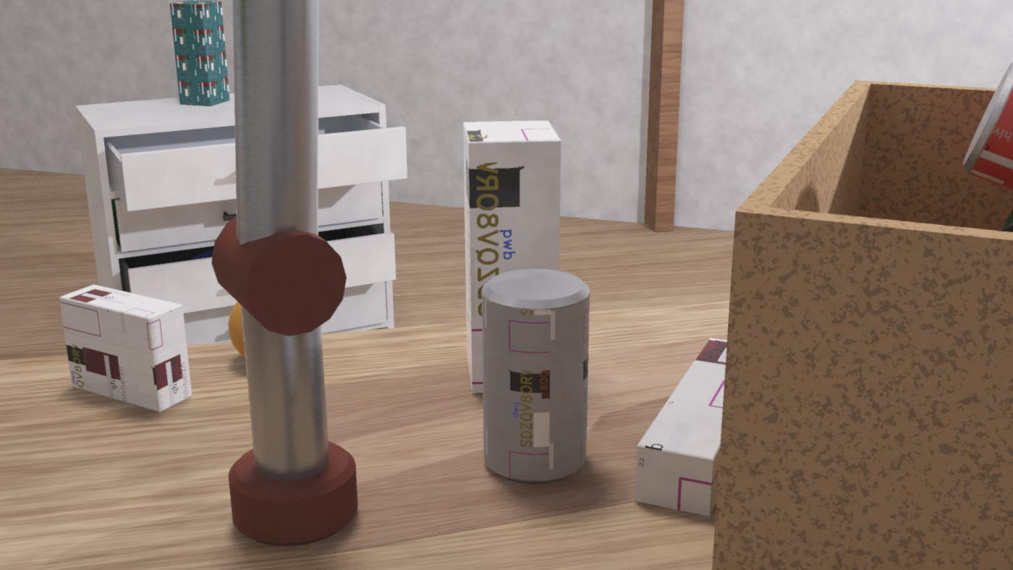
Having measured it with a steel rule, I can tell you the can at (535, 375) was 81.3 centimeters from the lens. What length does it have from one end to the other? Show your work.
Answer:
Distance from the camera = 81.3 cm (given)
Edges: (535, 269), (535, 483)
Span in the image = 483 - 269 = 214 px
Focal length ≈ 1130 px
Physical span = distance from the camera × span in the image / focal length = 81.3 × 214 / 1130 = 15.4 cm
